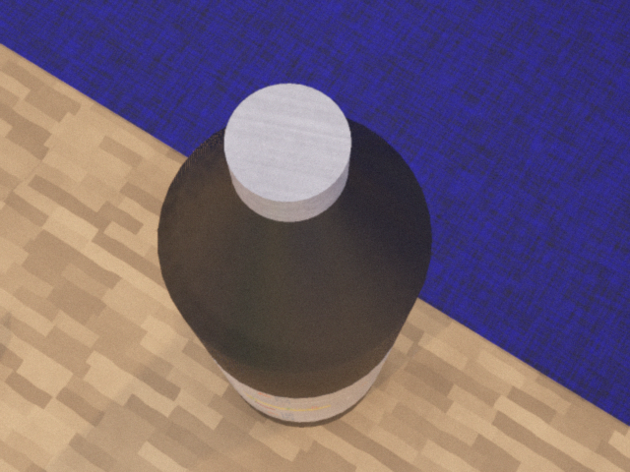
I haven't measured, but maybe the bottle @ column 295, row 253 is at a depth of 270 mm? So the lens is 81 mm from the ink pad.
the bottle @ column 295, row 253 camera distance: 238 mm
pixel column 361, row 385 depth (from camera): 386 mm
